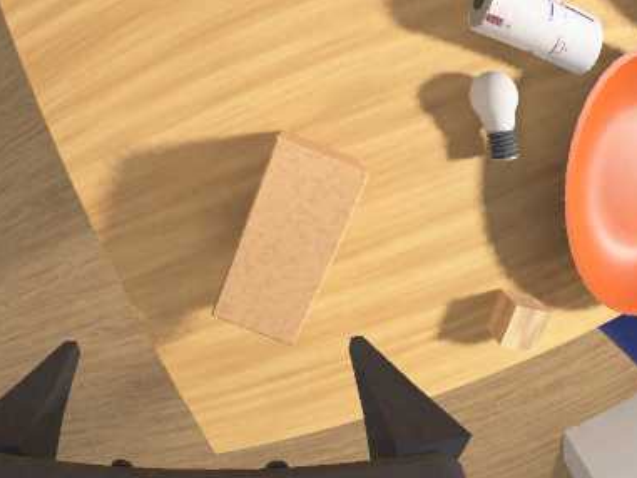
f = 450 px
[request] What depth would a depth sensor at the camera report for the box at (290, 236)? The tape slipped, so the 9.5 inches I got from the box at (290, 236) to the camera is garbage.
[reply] 5.5 inches
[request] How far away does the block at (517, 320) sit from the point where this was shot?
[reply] 7 inches
